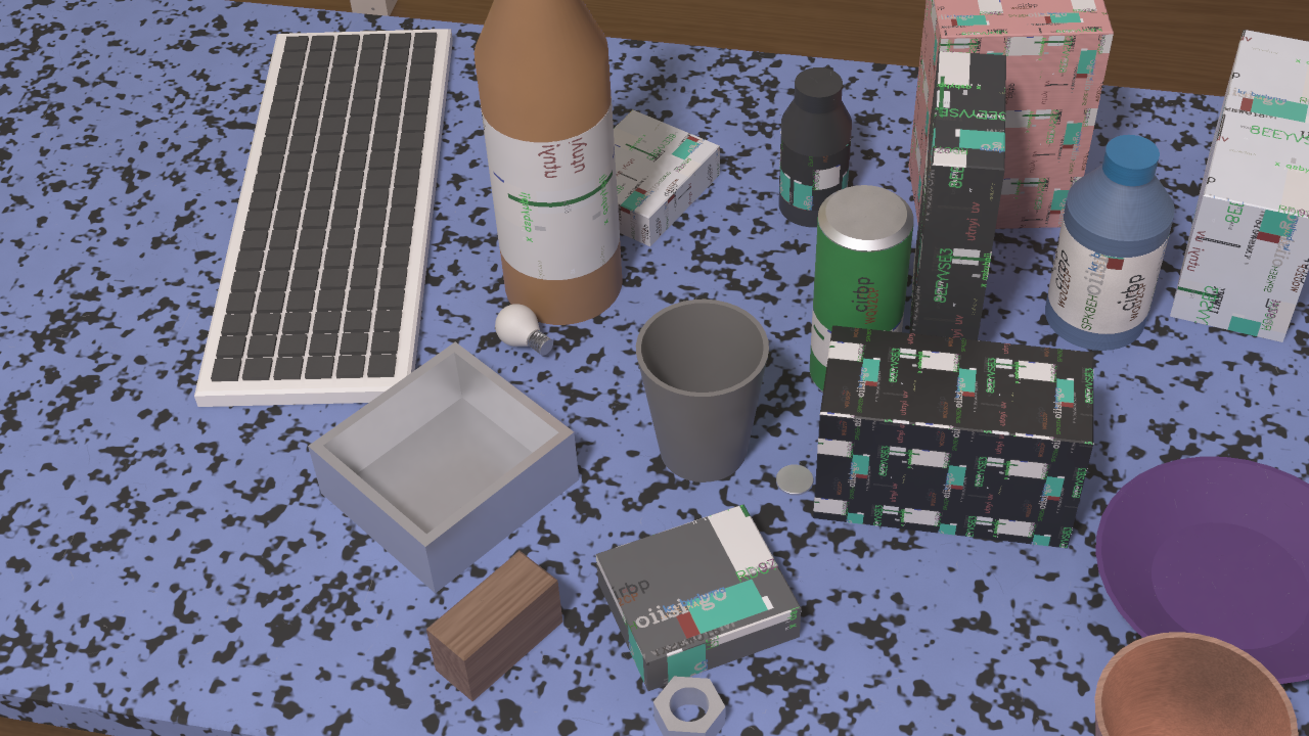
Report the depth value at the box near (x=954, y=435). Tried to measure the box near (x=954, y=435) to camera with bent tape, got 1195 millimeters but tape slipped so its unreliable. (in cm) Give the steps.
Actual size ≈ 14.2 cm
Edge pixels: (820, 423), (1091, 451)
Size in the image = sqrt((1091 - 820)^2 + (451 - 423)^2) = 272 px
Focal length ≈ 1720 px
Distance from the camera = focal length * actual size / size in the image = 1720 * 14.2 / 272 = 89.8 cm
